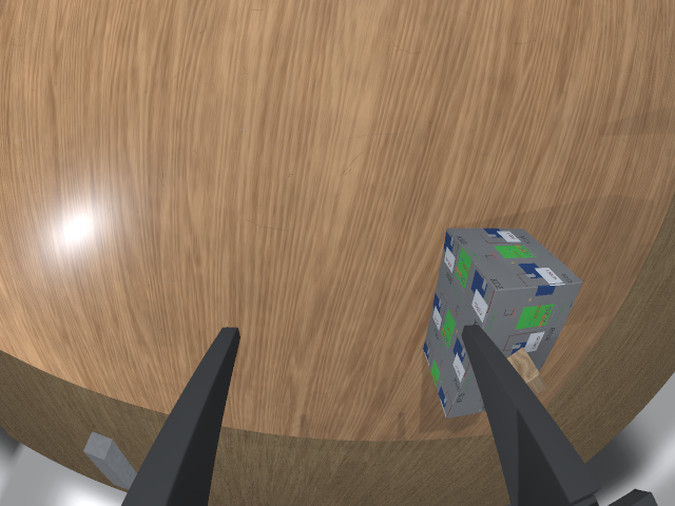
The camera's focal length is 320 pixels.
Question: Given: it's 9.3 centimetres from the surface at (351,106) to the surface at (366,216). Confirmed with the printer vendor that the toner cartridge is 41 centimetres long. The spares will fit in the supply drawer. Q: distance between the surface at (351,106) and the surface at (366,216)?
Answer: 9.3 centimetres.

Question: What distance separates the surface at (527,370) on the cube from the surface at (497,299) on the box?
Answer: Roughly 7.1 centimetres.

